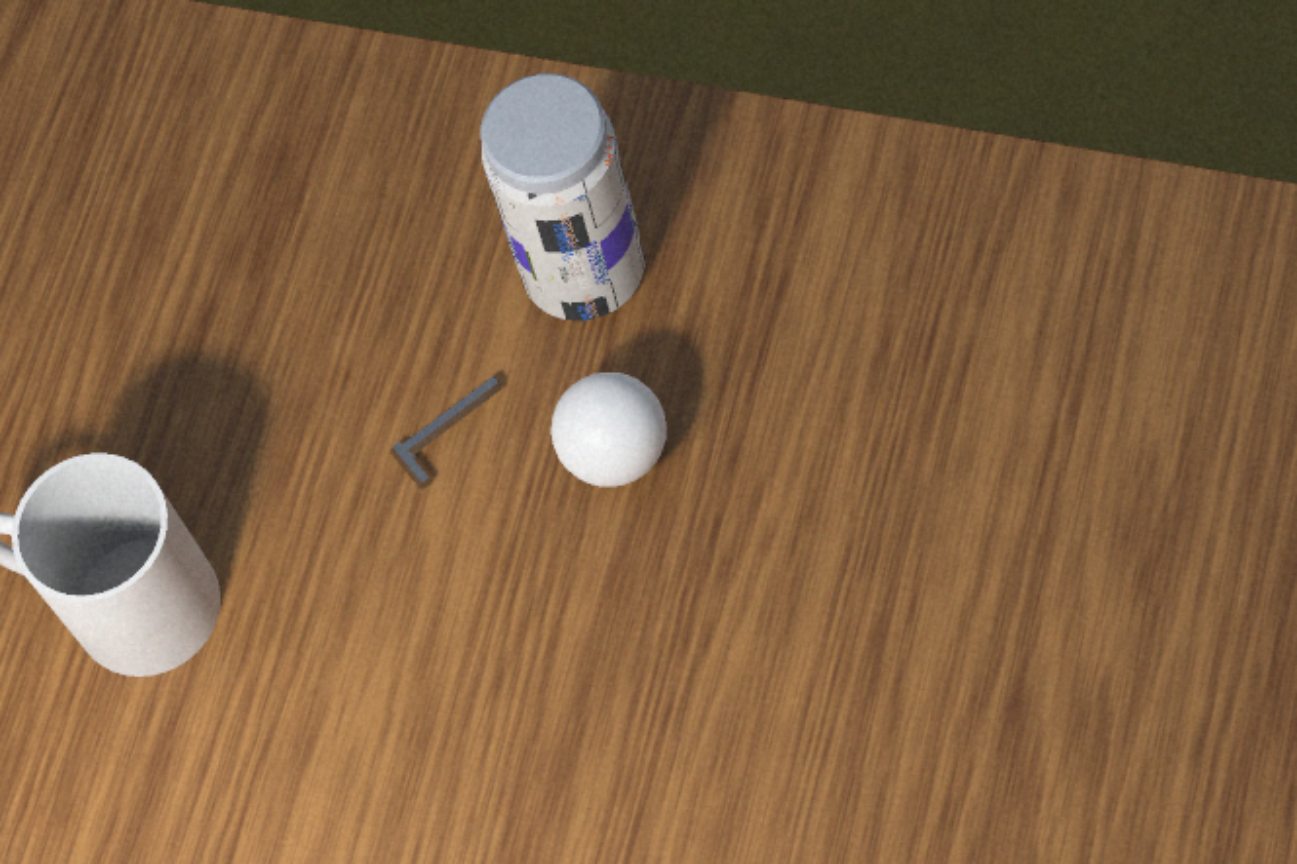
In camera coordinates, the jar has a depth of 1.45 m.
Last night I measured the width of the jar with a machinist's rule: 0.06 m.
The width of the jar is 0.06 m.
